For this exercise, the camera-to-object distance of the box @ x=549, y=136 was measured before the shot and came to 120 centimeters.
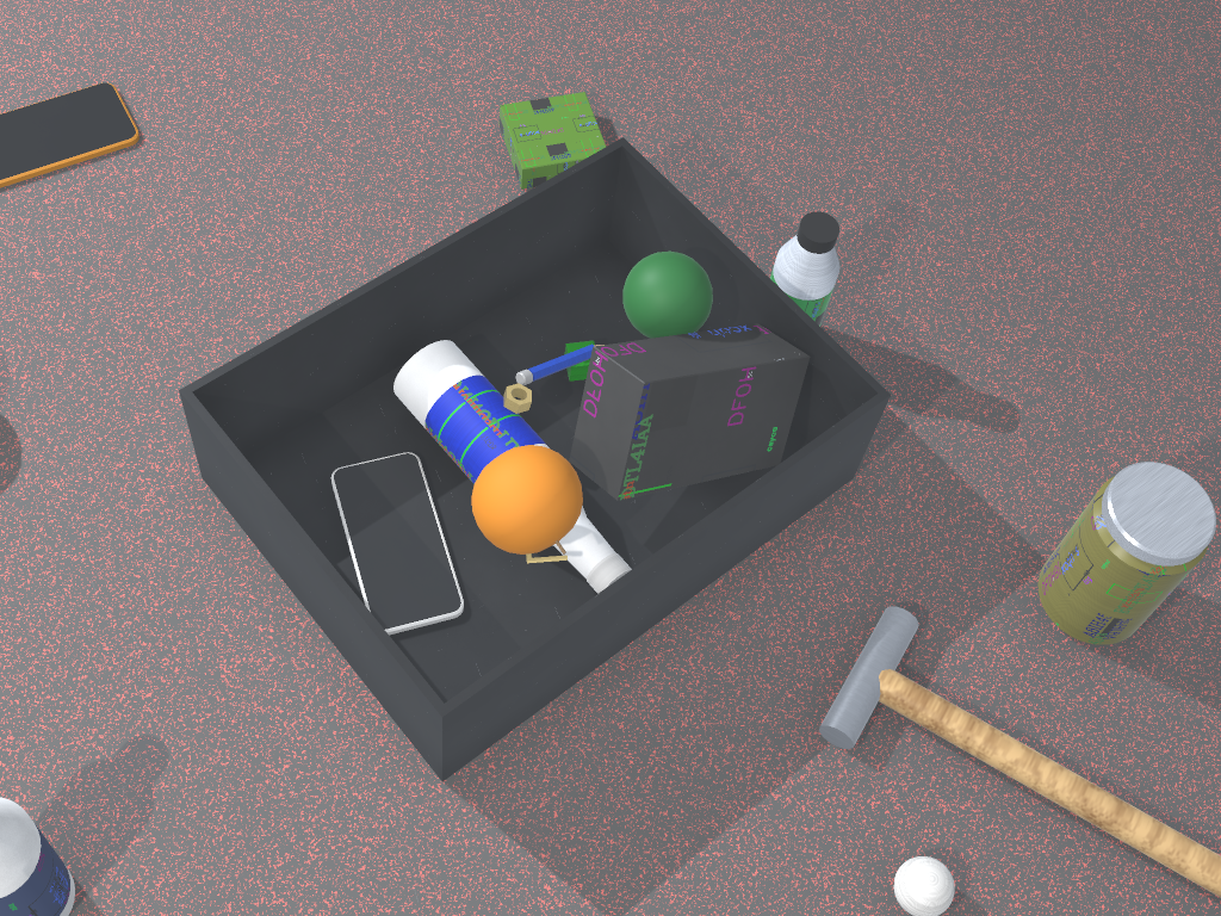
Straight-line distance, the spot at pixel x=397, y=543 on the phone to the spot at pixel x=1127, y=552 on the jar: 46 centimeters.
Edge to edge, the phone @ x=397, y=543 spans 6 centimeters.
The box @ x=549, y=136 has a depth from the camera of 120 centimeters.
